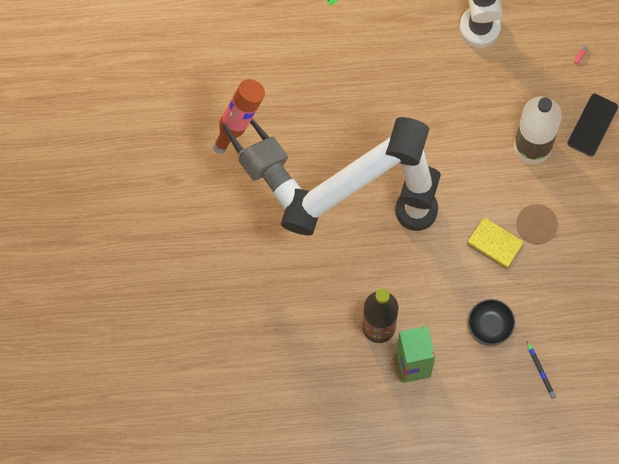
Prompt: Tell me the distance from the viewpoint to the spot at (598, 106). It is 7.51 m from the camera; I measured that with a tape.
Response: It's 7.51 m.

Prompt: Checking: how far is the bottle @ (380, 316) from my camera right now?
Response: 7.05 m from the camera.

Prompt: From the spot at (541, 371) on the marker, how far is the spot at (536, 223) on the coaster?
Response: It comes to 0.47 m.

